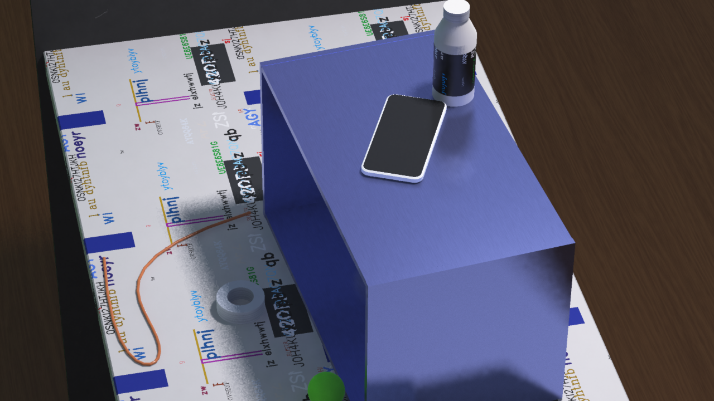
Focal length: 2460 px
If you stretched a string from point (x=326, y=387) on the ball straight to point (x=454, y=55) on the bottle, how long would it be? About 0.41 m
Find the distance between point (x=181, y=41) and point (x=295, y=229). About 0.43 m
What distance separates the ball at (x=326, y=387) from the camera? About 2.79 m
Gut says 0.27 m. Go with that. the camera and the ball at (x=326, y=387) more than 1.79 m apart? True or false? True
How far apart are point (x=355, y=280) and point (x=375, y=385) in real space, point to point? About 0.27 m
